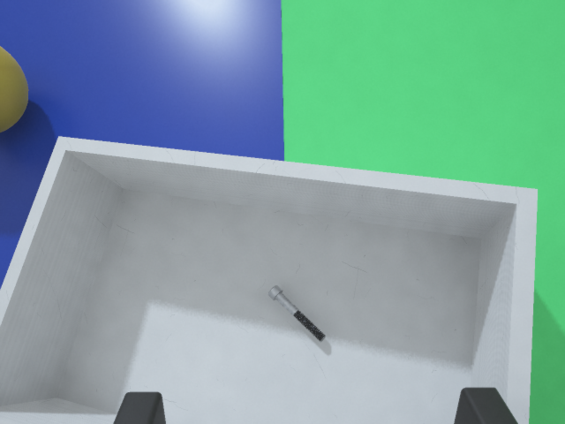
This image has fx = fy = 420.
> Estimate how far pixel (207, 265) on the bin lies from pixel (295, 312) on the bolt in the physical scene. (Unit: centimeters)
5.1 cm.
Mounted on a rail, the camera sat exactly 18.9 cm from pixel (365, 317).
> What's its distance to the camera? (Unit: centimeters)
18.9 cm.
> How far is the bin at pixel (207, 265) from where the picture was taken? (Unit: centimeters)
21.1 cm.
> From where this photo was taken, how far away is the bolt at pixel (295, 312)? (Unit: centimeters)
19 cm.
